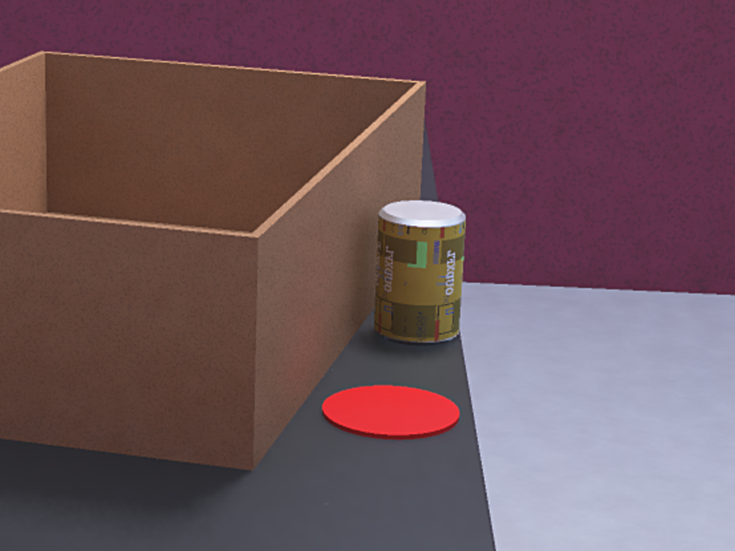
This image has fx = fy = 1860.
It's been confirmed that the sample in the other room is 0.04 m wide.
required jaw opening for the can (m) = 0.07
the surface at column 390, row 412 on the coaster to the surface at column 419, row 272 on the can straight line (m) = 0.18
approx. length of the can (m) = 0.12
